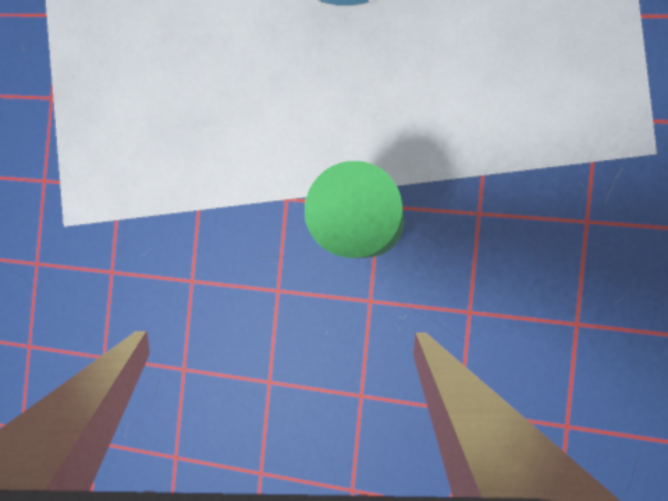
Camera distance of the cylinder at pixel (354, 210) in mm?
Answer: 229 mm
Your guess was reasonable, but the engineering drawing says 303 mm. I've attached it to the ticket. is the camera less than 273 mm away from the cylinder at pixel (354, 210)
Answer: no
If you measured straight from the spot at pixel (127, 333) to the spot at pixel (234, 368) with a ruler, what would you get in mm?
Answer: 95 mm
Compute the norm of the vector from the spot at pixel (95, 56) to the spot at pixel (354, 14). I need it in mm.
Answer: 216 mm
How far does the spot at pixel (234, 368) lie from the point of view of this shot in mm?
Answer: 422 mm
